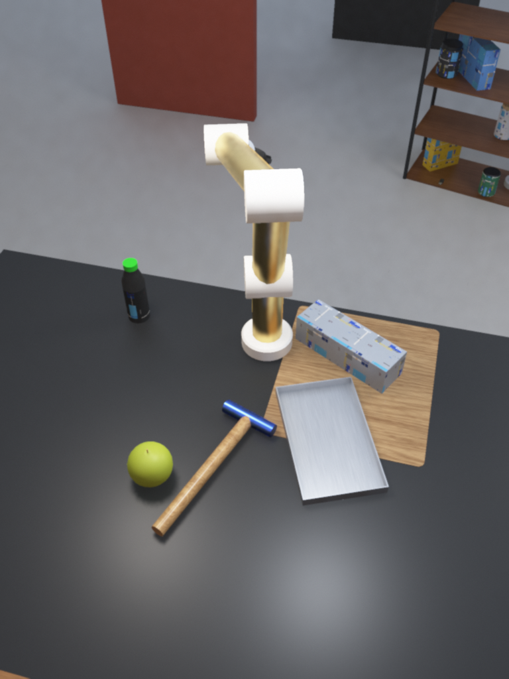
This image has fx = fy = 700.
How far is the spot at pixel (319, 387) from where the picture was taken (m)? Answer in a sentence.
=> It's roughly 1.412m from the lens.
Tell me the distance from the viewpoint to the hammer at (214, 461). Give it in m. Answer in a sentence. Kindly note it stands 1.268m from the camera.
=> The answer is 1.268m.
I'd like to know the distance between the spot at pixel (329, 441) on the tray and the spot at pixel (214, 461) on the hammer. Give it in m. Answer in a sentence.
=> I get 0.224m.
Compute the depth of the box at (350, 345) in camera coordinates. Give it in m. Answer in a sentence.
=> The depth is 1.401m.
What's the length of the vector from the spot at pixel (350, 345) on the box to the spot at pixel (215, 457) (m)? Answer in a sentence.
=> It comes to 0.357m.
